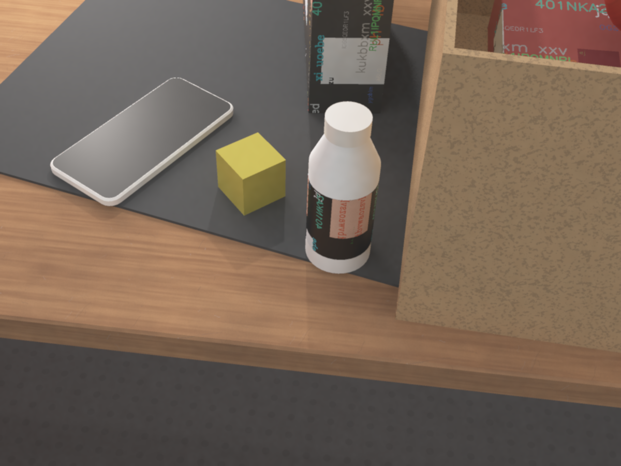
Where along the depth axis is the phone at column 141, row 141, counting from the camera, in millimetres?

671

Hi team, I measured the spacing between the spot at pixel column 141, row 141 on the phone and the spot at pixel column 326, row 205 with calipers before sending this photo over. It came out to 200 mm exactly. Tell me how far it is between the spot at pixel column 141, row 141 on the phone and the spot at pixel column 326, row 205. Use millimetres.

200

